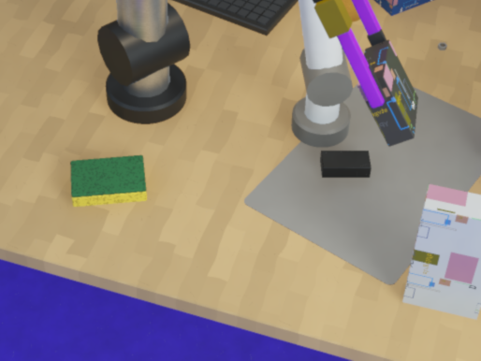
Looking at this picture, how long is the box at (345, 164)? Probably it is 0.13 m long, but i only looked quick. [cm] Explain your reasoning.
Depth ≈ 147.6 cm
Edges: (320, 164), (370, 164)
Apparent size = 370 - 320 = 50 px
Focal length ≈ 1030 px
Actual size = depth × apparent size / focal length = 147.6 × 50 / 1030 = 7.2 cm
